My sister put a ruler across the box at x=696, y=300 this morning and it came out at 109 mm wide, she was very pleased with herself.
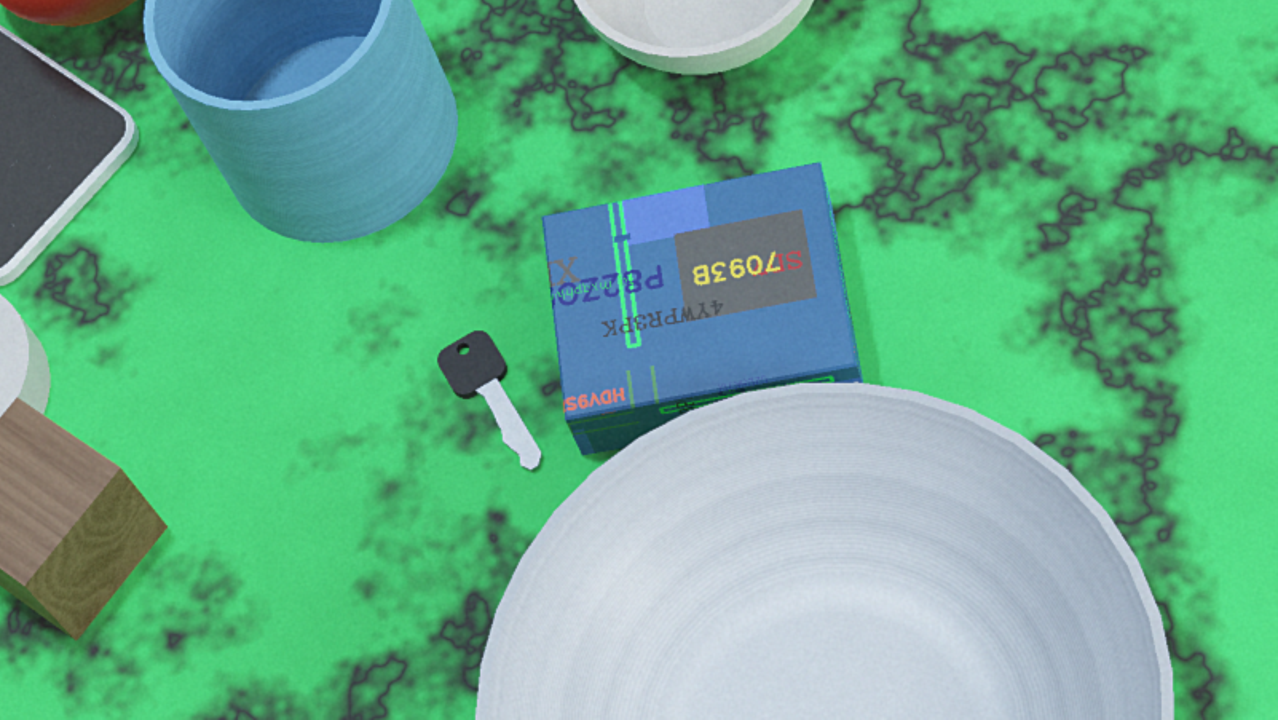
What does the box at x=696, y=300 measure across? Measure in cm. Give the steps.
Actual size = 10.9 cm (your figure)
So the width is 10.9 cm.
